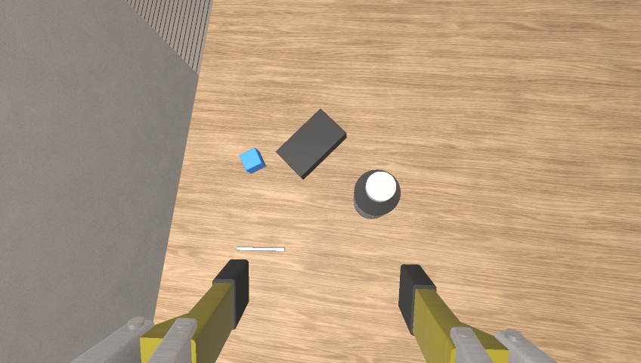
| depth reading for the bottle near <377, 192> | 30 centimeters |
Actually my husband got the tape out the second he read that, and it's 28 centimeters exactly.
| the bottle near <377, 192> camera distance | 28 centimeters |
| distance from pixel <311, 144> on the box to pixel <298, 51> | 16.3 centimeters |
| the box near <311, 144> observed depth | 42 centimeters |
